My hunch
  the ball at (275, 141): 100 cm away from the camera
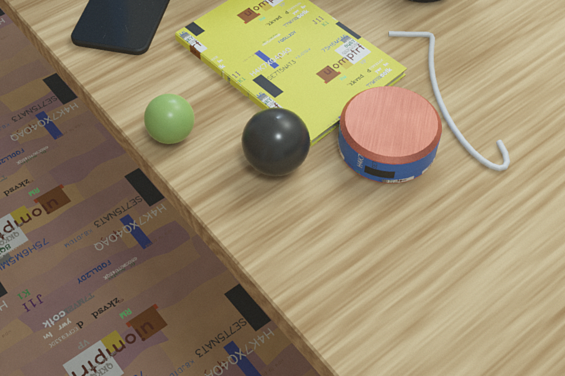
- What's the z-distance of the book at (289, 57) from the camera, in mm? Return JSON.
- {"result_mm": 721}
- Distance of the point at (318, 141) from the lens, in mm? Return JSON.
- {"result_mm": 675}
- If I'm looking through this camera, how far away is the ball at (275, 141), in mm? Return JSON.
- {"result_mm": 609}
